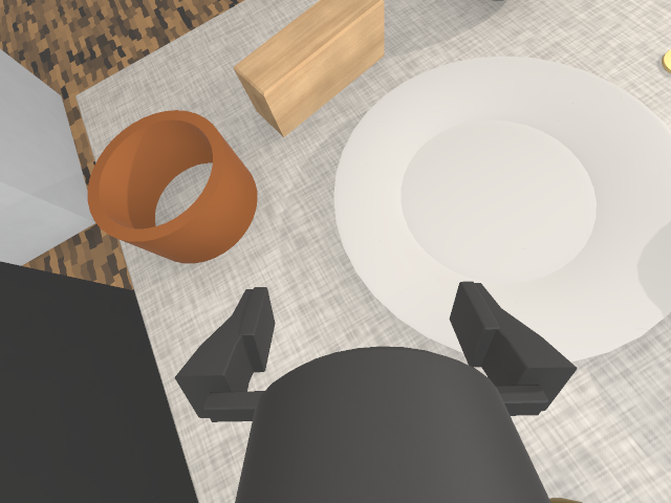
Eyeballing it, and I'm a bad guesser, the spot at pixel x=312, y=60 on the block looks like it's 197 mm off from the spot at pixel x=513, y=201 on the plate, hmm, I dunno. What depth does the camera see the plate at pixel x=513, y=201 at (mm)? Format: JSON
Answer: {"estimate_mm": 186}
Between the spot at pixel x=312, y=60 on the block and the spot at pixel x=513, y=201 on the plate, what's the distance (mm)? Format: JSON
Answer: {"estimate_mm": 161}
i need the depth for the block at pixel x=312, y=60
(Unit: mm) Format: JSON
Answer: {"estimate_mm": 199}
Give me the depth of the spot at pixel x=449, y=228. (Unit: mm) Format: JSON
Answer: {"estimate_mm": 187}
